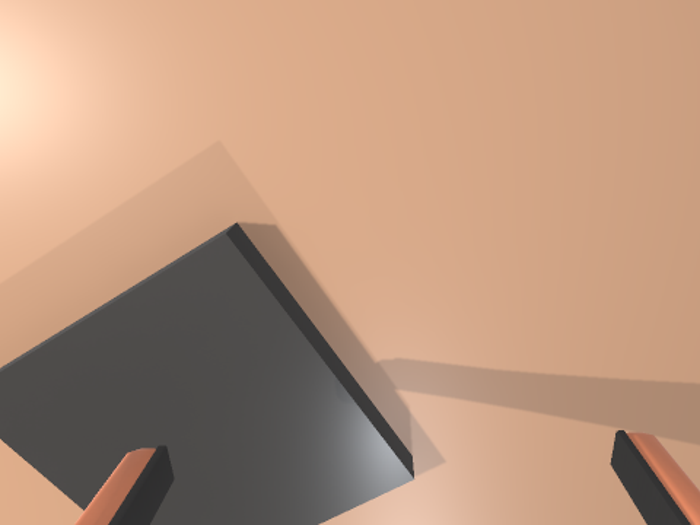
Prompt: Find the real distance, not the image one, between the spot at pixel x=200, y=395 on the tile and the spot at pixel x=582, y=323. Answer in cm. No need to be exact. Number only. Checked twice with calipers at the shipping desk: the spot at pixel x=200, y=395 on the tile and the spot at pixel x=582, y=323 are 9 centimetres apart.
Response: 9

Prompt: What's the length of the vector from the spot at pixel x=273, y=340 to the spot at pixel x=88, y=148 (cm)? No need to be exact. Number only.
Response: 5

